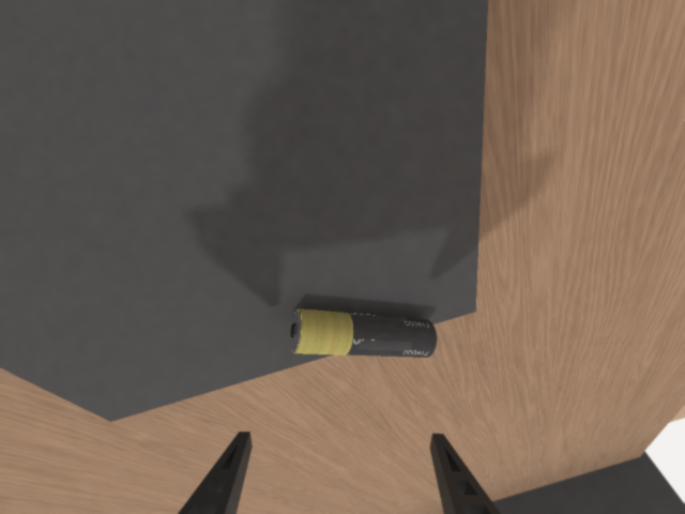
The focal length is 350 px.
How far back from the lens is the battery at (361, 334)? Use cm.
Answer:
14.6
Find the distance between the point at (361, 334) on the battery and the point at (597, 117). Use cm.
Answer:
11.4
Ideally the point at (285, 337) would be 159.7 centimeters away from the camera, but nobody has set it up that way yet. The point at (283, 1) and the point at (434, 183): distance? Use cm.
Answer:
6.8
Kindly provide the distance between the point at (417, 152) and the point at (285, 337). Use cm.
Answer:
10.2
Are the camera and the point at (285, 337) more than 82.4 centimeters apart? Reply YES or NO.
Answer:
NO
